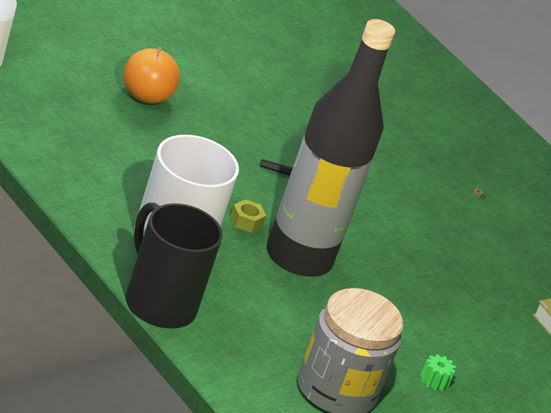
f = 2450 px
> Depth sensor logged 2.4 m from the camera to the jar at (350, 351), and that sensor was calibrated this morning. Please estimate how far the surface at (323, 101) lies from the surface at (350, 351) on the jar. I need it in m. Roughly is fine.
0.3 m
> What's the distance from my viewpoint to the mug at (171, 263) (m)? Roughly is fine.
2.4 m
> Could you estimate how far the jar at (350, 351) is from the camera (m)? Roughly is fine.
2.4 m
